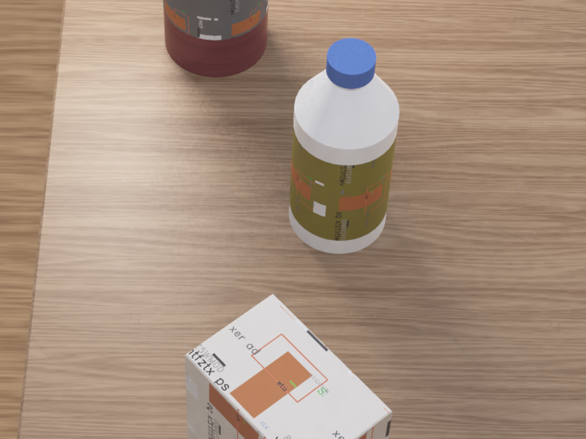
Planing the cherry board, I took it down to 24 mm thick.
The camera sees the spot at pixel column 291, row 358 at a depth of 865 mm.
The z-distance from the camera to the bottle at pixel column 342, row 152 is 1029 mm.
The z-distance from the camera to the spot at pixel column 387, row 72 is 1215 mm.
